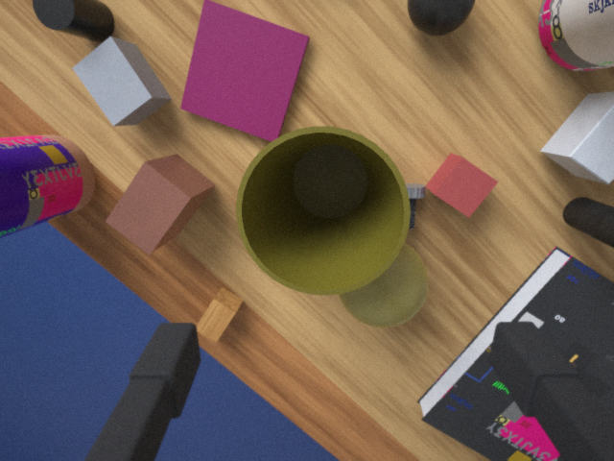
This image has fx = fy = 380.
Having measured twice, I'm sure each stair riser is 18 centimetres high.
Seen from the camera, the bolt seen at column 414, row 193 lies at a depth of 27 centimetres.
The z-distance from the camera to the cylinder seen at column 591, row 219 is 25 centimetres.
